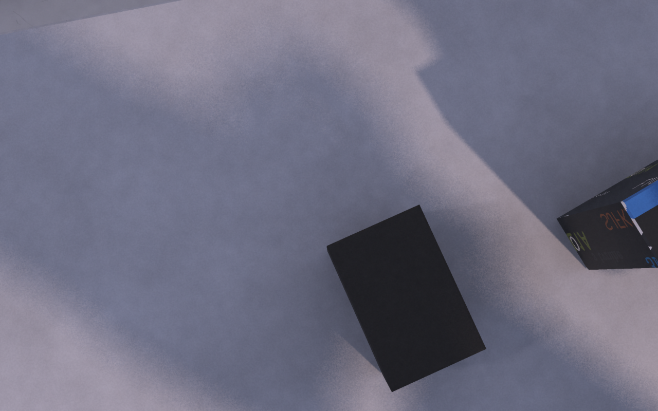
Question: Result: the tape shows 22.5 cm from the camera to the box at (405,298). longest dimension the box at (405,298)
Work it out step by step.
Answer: Distance ≈ 22.5 cm, as given
Opposite edges: (372, 225), (438, 370)
Apparent span = √((438 − 372)² + (370 − 225)²) = 159 px
Focal length ≈ 700 px
Physical span = distance × apparent span ÷ focal length = 22.5 × 159 ÷ 700 = 5.1 cm
